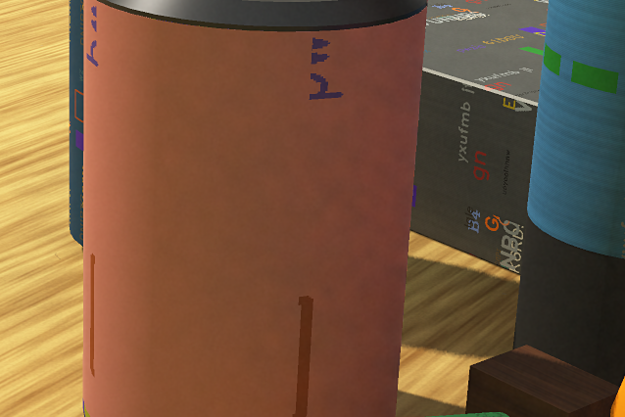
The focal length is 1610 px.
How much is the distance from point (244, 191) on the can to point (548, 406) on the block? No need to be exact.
0.09 metres.
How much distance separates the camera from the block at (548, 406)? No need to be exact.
0.36 metres.
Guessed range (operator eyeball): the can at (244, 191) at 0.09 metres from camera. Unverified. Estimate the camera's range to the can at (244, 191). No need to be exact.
0.33 metres.
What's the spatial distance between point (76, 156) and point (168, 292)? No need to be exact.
0.14 metres.
